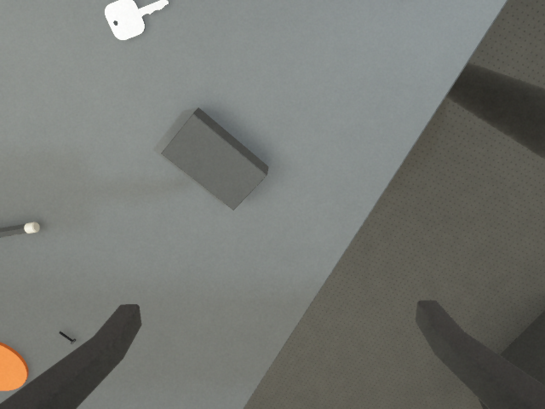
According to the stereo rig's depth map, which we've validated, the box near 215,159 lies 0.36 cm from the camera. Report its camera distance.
That 0.36 cm doesn't fit this picture. I'd estimate 0.36 metres.
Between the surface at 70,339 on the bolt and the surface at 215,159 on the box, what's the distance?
0.314 metres.
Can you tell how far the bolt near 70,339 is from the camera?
0.494 metres.
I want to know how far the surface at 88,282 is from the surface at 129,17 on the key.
0.288 metres.
